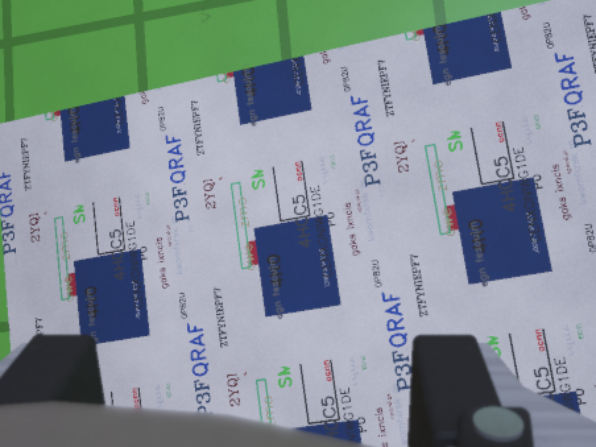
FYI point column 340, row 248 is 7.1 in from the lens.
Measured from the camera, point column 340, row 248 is 7.1 in away.
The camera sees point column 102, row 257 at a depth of 7.7 in.
